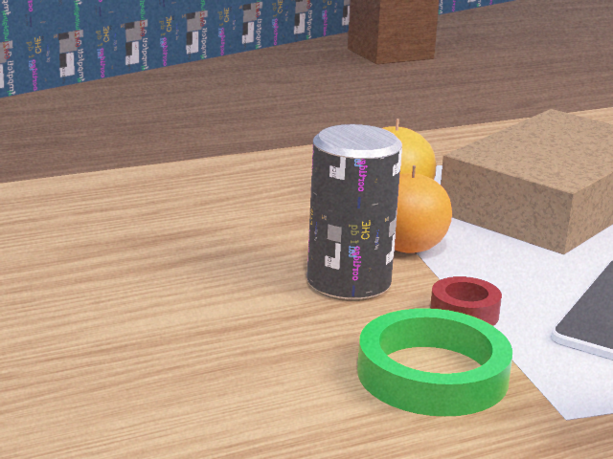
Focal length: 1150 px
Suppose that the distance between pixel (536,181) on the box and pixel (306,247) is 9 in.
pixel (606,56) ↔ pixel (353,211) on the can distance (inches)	157
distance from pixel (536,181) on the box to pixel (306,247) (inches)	9
